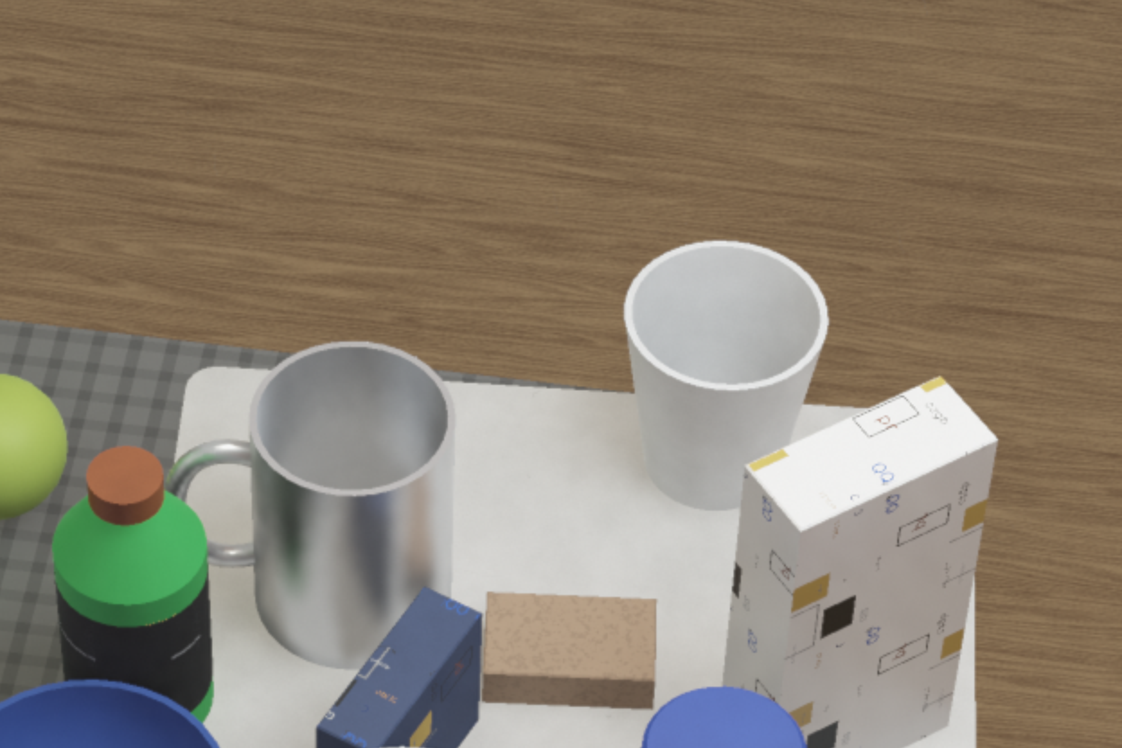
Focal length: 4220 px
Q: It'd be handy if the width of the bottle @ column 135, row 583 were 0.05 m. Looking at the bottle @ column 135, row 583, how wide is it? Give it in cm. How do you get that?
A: Depth ≈ 167.6 cm
Opposite edges: (56, 590), (207, 581)
Apparent size = √((207 − 56)² + (590 − 581)²) = 151 px
Actual size = depth × apparent size ÷ focal length = 167.6 × 151 ÷ 4220 = 6.0 cm
